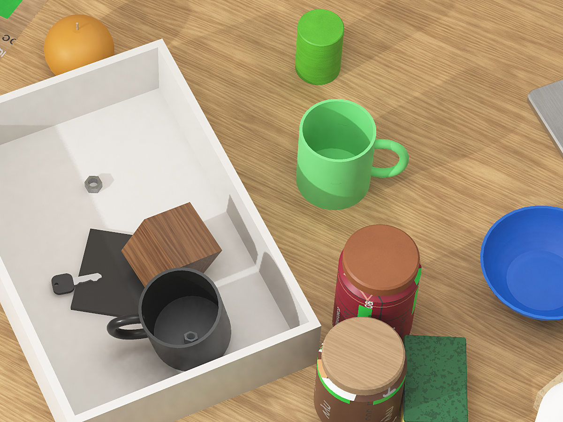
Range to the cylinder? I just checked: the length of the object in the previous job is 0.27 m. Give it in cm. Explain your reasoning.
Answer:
Real size ≈ 8.4 cm
Edge pixels: (316, 84), (322, 9)
Size in pixels = sqrt((322 - 316)^2 + (84 - 9)^2) = 75 px
Focal length ≈ 2030 px
Distance from the camera = focal length * real size / size in pixels = 2030 * 8.4 / 75 = 227.4 cm
